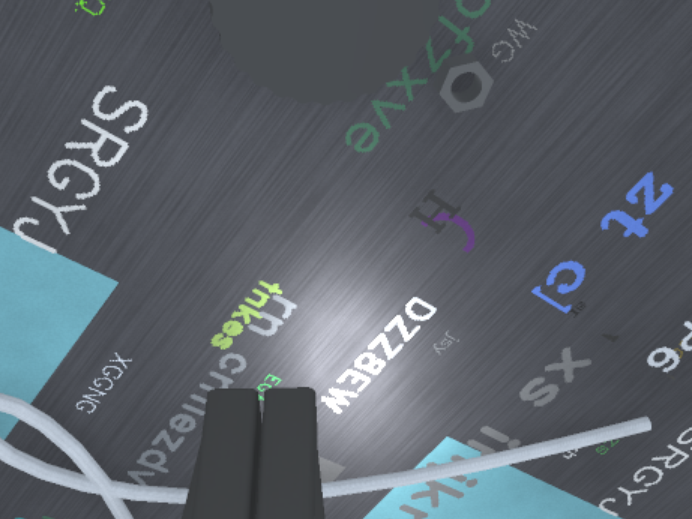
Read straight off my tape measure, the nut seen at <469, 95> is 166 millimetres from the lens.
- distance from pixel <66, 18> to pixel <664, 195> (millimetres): 132
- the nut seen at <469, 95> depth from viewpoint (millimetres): 166
